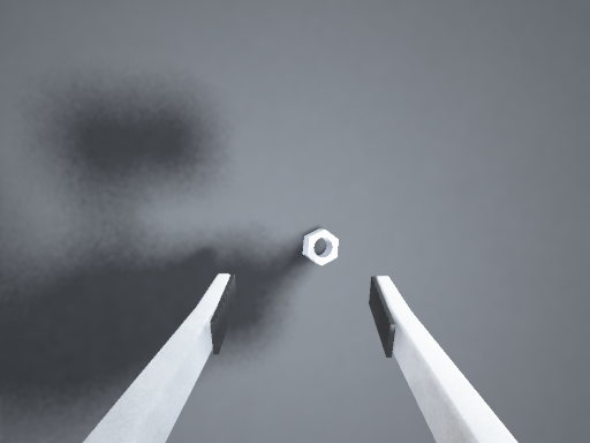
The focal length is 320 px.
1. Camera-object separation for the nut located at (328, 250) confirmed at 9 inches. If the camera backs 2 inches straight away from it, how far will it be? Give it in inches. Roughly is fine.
11 inches
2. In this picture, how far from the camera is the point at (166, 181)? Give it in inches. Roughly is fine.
8 inches
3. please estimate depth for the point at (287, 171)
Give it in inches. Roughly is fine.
9 inches
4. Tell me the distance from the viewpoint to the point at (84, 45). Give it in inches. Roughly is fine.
7 inches
